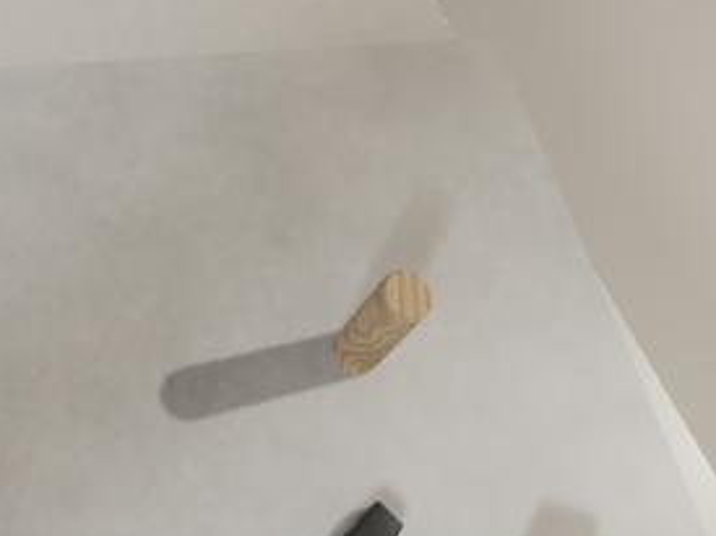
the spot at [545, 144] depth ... 142.3 cm
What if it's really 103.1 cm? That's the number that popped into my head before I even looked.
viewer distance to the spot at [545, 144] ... 142.3 cm
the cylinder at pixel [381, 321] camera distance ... 39.7 cm
